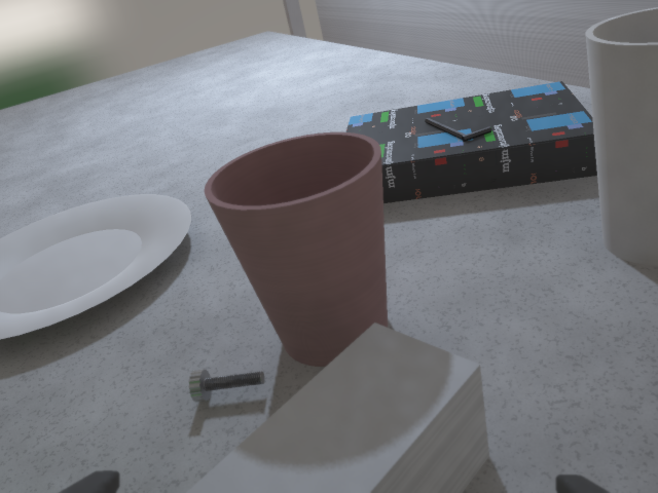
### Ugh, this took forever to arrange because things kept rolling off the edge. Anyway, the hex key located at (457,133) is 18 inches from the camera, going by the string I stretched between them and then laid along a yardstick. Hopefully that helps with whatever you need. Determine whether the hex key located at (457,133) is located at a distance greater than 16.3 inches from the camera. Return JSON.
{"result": true}

